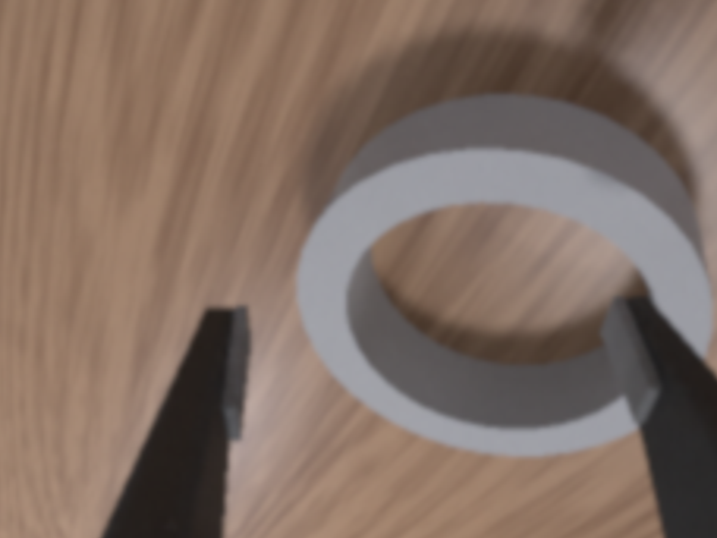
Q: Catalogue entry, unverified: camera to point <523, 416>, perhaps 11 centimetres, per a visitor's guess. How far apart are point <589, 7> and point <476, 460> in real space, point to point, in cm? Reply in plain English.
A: As the crow flies, point <589, 7> to point <476, 460> is 16.5 centimetres.
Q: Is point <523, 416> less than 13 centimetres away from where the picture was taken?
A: Nope.
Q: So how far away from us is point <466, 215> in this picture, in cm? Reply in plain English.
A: The distance from the camera to point <466, 215> is 17.7 centimetres.
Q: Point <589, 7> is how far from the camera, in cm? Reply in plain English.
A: The z-distance from the camera to point <589, 7> is 13.4 centimetres.
